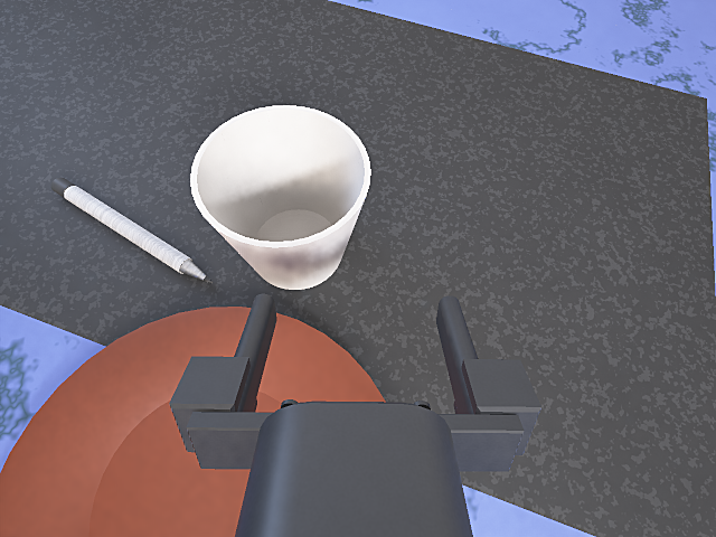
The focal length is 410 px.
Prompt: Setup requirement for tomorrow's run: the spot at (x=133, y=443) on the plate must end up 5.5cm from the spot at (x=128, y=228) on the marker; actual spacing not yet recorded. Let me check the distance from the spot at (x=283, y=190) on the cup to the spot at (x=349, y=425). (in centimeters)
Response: 19.6cm

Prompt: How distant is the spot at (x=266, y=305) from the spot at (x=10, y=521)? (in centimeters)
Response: 16.4cm

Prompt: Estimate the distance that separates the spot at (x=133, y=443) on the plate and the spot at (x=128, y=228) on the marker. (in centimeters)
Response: 12.9cm

